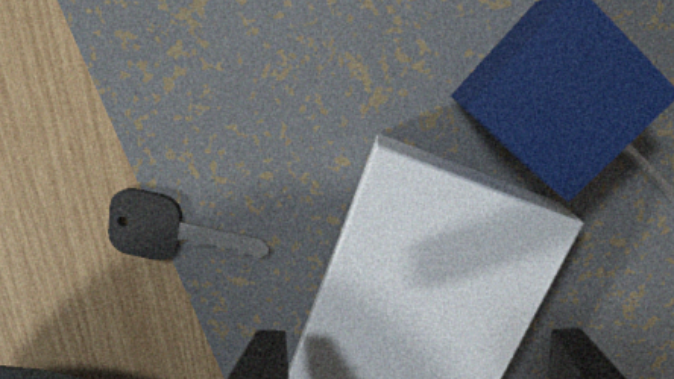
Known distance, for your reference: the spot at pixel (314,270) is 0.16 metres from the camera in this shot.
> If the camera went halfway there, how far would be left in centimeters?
That comes to 8cm.
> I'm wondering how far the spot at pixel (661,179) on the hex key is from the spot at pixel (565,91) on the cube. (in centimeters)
Straight line: 5.5cm.
